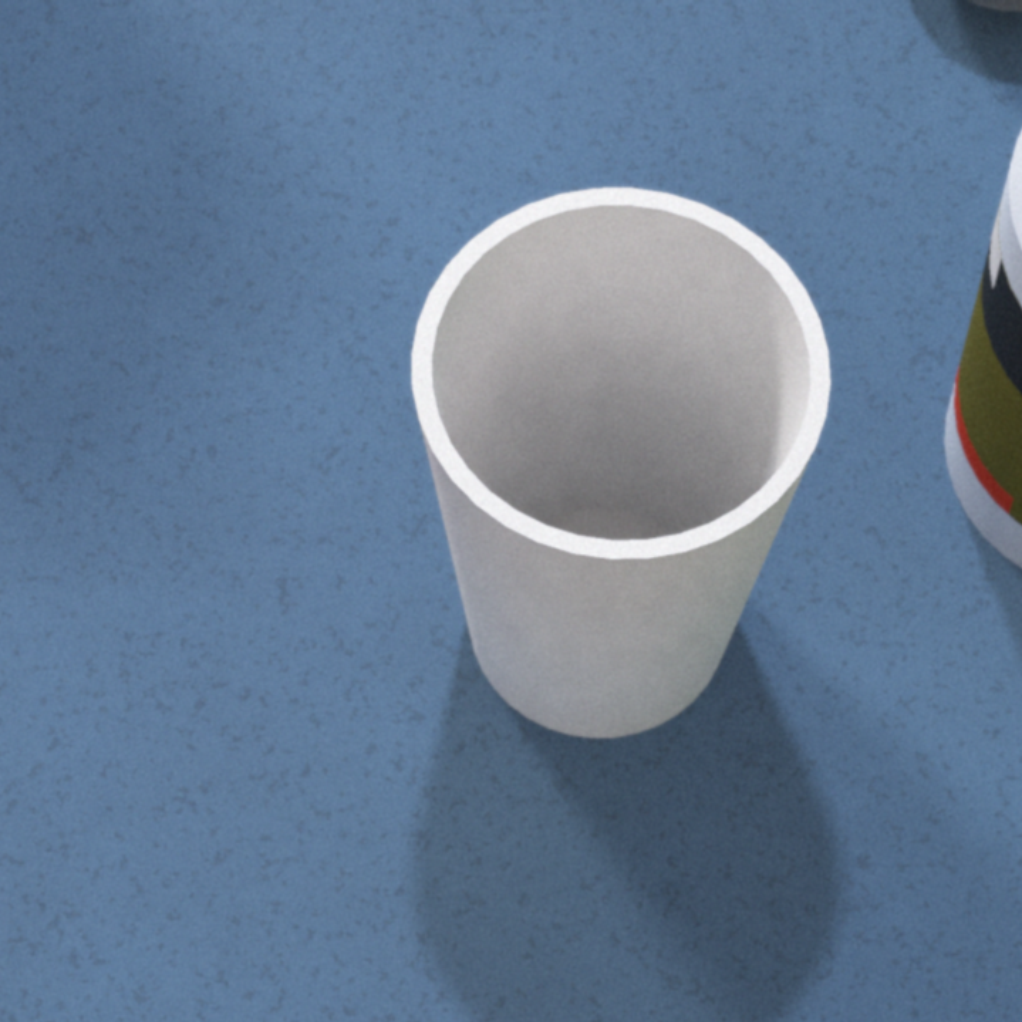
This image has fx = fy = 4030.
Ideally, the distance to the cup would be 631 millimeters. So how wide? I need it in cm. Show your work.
Depth ≈ 63.0 cm
Edges: (440, 501), (824, 410)
Size in the image = √((824 − 440)² + (501 − 410)²) = 395 px
Real size = depth × size in the image / focal length = 63.0 × 395 / 4030 = 6.2 cm
